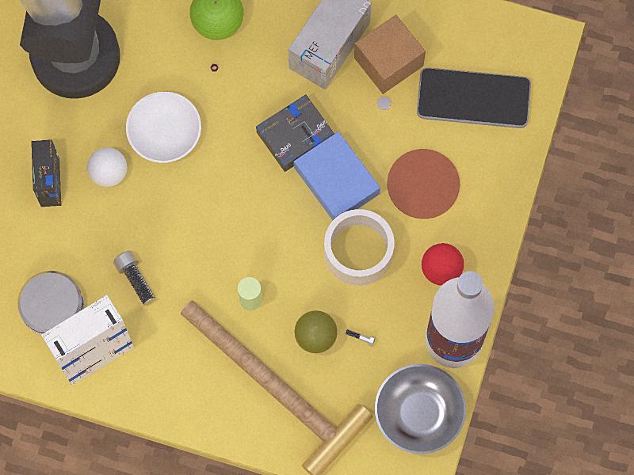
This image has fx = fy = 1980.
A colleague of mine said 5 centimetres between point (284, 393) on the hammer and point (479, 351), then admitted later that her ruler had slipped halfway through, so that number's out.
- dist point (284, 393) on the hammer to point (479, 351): 26 centimetres
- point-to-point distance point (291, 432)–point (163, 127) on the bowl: 46 centimetres
